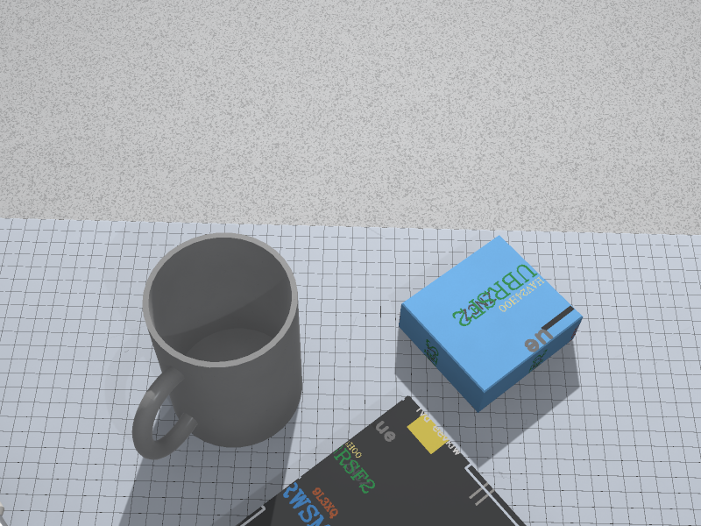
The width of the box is 83 mm.
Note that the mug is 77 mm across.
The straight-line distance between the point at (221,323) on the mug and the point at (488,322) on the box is 157 mm.
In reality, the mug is 77 mm wide.
